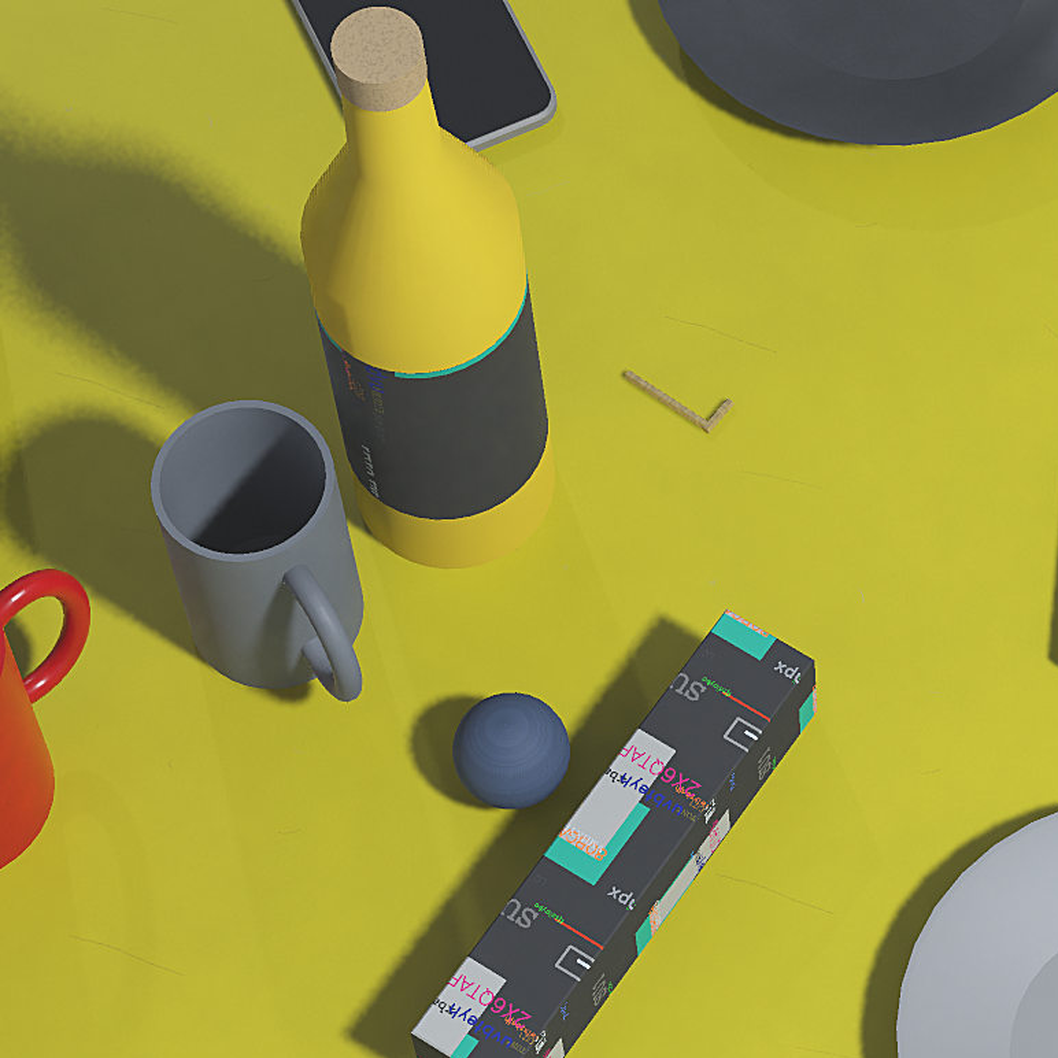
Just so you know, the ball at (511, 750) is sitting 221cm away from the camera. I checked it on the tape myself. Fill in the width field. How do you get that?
Distance = 221.0 cm (from the question)
Edge pixels: (470, 792), (551, 710)
Size in the image = sqrt((551 - 470)^2 + (792 - 710)^2) = 115 px
Focal length ≈ 5030 px
True size = distance * size in the image / focal length = 221.0 * 115 / 5030 = 5.1 cm
